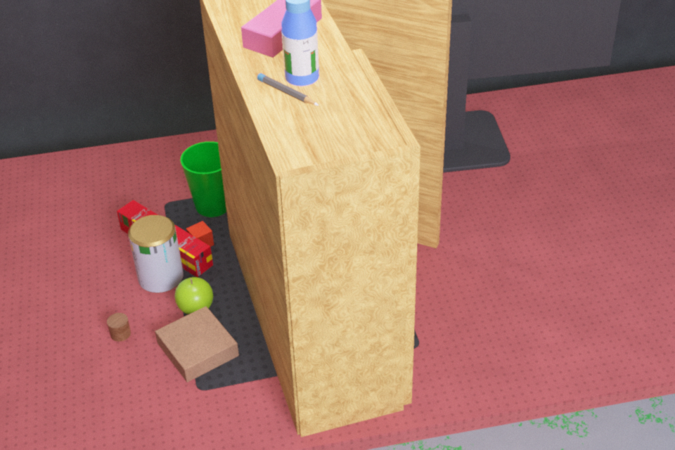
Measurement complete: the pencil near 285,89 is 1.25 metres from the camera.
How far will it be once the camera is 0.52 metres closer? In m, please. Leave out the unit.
0.73

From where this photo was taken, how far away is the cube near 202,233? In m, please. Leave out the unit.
1.72

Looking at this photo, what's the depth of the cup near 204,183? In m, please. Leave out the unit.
1.73

